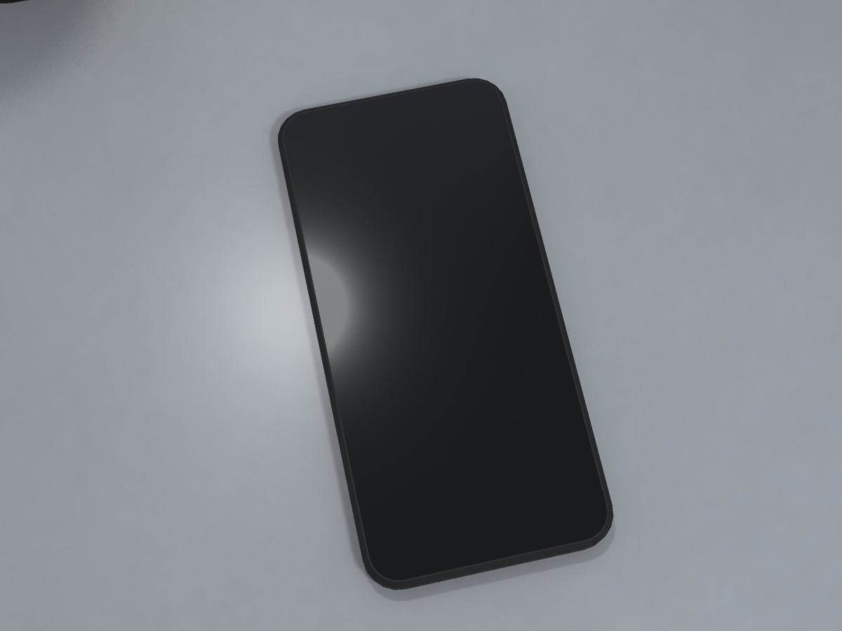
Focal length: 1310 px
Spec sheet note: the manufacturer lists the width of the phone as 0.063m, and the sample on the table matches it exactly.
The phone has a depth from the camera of 0.336m.
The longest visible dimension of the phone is 0.131m.
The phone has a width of 0.063m.
